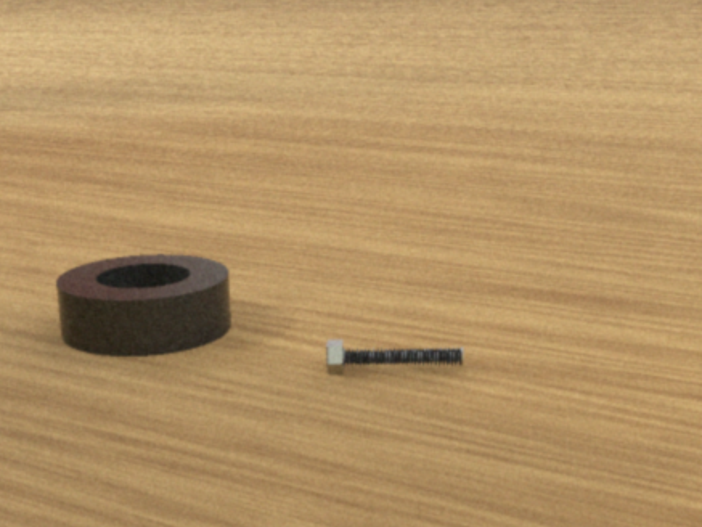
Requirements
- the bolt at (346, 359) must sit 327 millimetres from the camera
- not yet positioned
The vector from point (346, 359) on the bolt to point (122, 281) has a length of 99 millimetres.
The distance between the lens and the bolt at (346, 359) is 341 millimetres.
